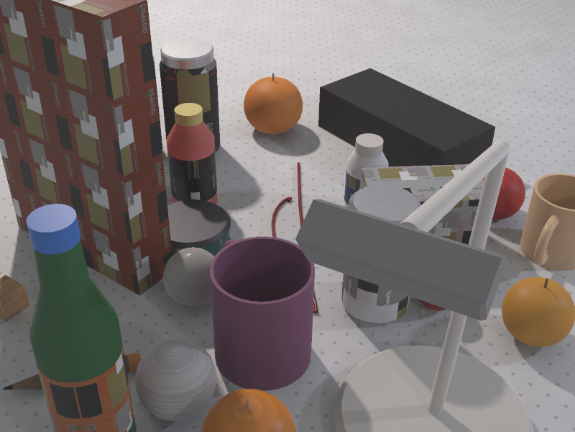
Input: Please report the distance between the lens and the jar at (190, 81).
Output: 35 inches.
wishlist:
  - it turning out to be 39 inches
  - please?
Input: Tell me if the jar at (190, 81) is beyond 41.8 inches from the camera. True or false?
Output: False.
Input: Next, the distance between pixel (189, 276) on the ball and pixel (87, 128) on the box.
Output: 6.4 inches.
